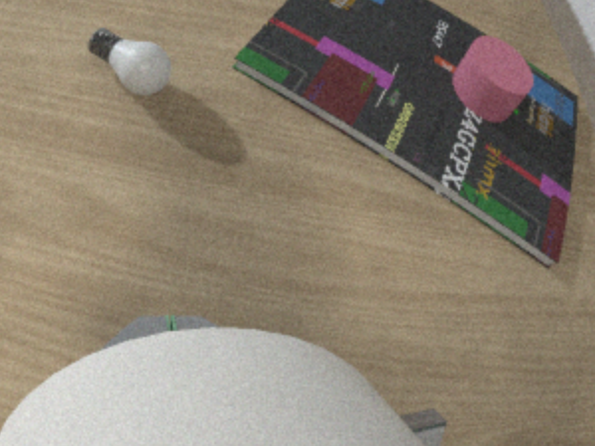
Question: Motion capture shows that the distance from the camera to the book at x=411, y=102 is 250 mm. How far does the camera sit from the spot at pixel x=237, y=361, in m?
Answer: 0.047m

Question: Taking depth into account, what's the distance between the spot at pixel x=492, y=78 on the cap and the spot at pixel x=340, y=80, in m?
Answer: 0.082m

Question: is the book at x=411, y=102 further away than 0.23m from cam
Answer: yes

